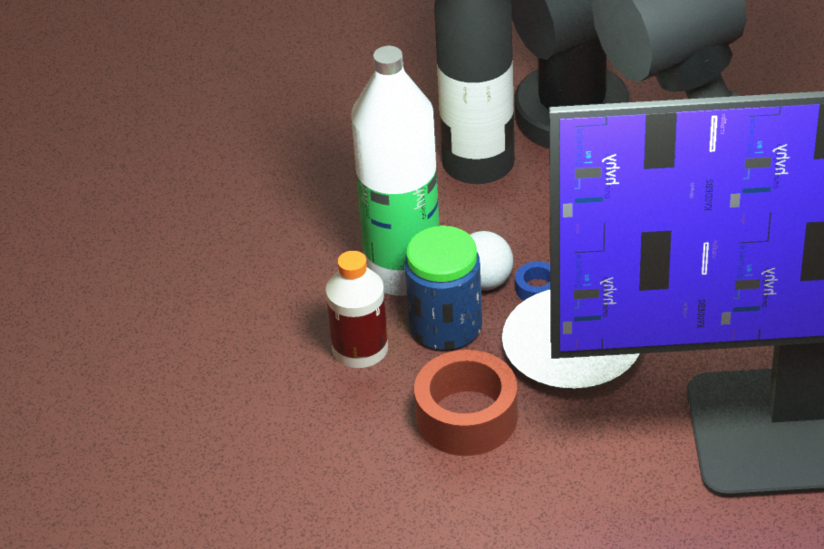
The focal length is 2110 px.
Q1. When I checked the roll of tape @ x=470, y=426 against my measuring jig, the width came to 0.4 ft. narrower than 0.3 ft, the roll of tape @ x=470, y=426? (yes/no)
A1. No.

